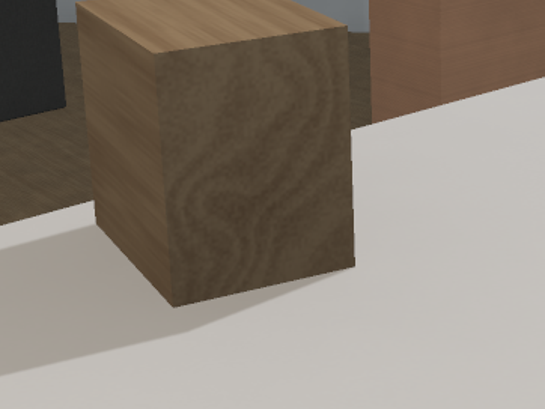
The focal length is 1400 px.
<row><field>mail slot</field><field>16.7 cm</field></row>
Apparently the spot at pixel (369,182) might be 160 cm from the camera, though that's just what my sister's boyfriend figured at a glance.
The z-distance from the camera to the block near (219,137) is 19.4 cm.
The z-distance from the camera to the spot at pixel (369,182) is 24.3 cm.
